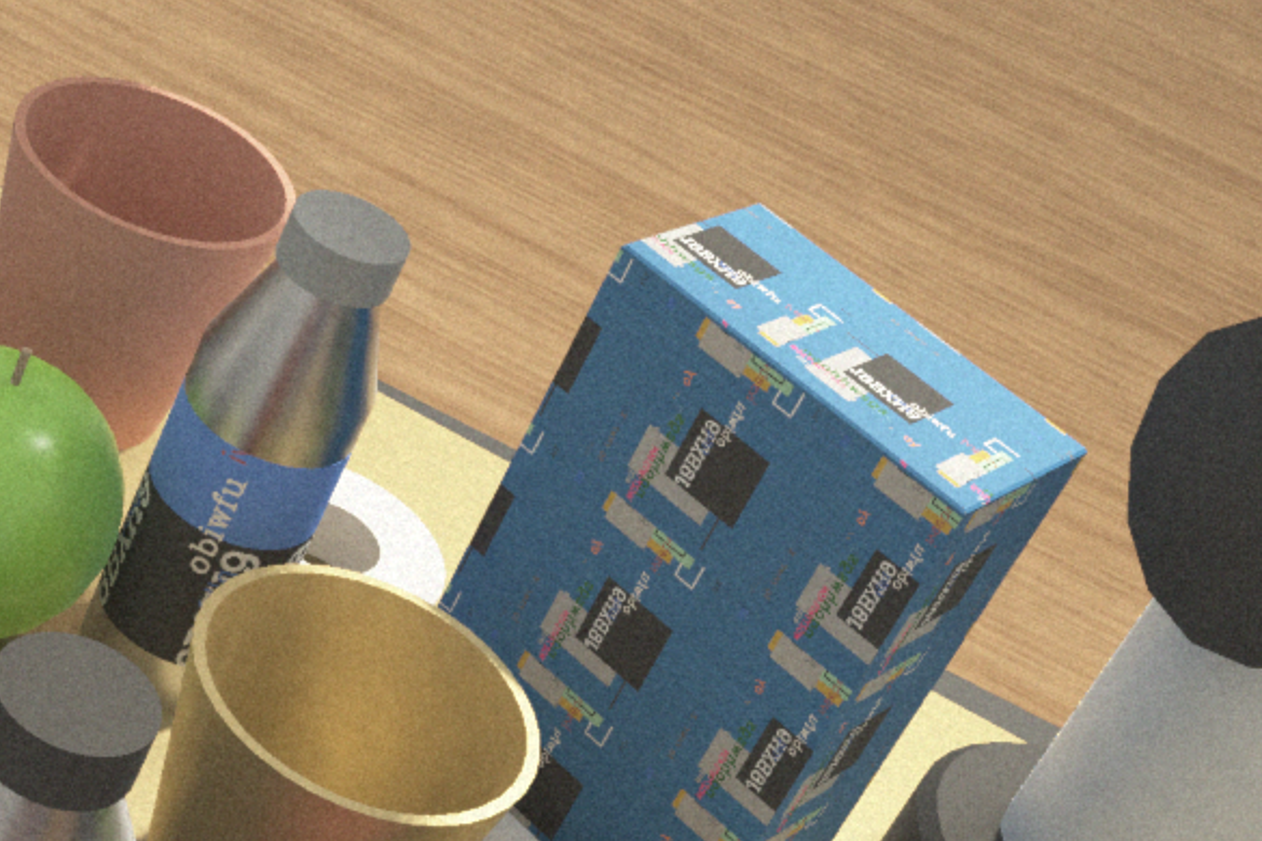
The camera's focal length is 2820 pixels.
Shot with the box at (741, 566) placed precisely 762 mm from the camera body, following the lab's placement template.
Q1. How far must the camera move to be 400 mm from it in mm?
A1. 362 mm

